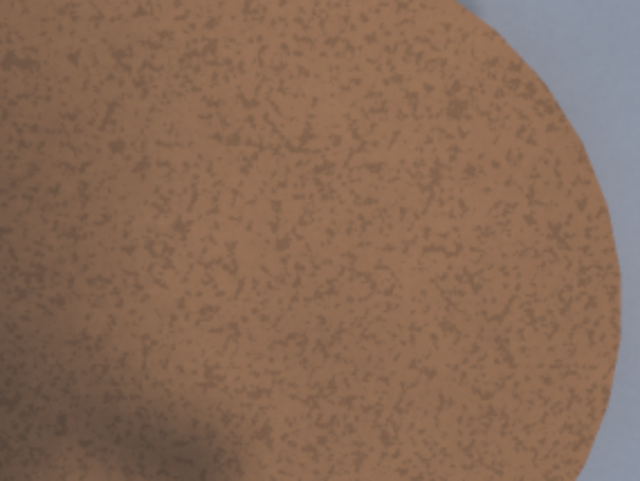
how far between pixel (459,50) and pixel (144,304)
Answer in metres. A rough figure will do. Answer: ~0.05 m.
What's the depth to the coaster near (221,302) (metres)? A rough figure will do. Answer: ~0.14 m.
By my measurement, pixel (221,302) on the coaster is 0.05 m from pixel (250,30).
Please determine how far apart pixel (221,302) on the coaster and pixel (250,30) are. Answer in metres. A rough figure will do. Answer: 0.05 m.
